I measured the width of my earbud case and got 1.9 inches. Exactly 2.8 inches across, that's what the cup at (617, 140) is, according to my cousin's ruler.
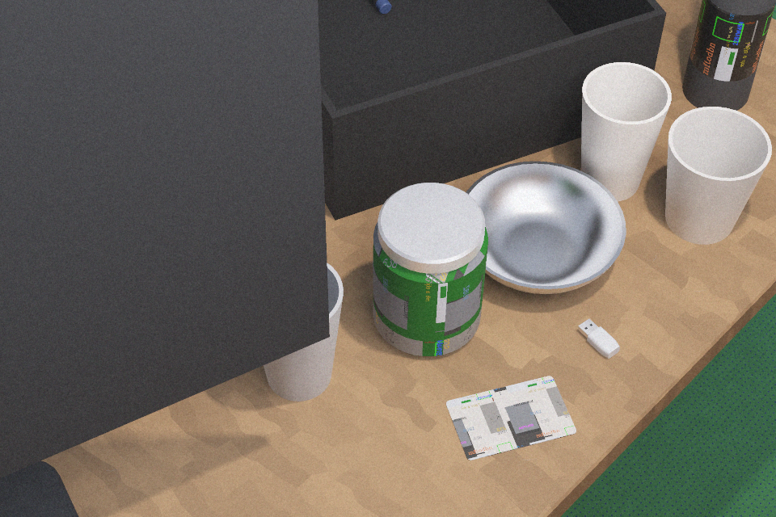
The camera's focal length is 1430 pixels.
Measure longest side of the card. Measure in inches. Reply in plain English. The span of the card along its longest direction is 3.7 inches.
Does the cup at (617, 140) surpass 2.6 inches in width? Yes
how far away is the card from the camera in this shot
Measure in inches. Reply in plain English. The card has a depth from the camera of 47.5 inches.
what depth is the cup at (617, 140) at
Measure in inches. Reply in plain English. The z-distance from the camera to the cup at (617, 140) is 50.7 inches.
